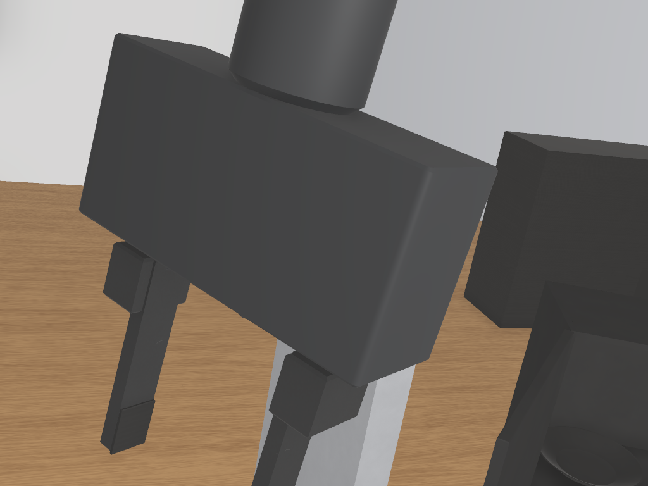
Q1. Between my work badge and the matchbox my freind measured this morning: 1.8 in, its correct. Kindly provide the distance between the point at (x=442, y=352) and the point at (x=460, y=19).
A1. approx. 98 in

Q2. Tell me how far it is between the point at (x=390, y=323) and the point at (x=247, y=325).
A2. approx. 109.6 in

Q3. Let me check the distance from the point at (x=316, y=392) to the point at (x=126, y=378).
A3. approx. 3.6 in

